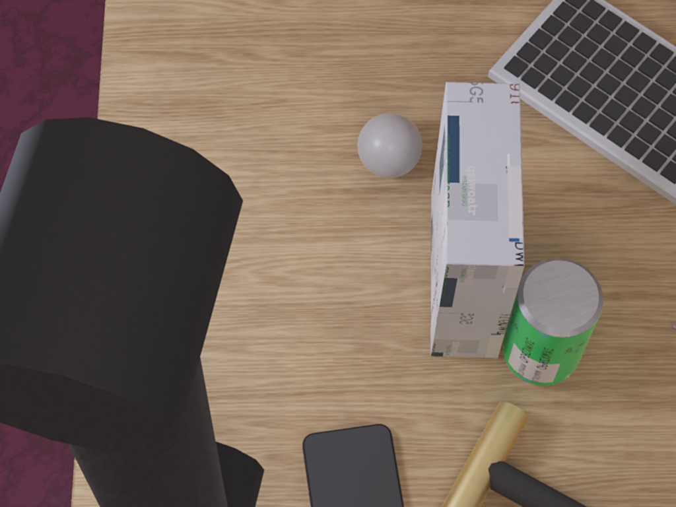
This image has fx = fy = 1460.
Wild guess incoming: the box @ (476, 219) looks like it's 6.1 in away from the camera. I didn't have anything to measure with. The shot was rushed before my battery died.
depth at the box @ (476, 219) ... 41.9 in
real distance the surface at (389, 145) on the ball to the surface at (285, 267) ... 5.5 in
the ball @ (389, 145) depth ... 49.2 in
